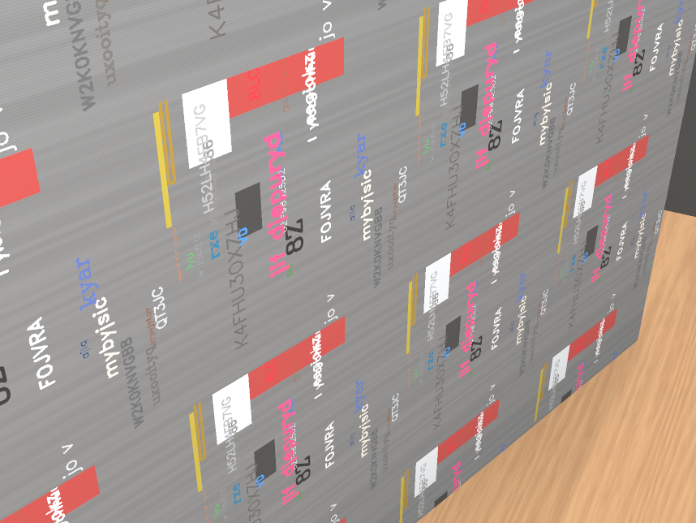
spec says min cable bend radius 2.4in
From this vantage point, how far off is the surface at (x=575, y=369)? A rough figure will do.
14in
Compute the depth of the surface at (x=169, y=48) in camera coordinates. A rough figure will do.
7in
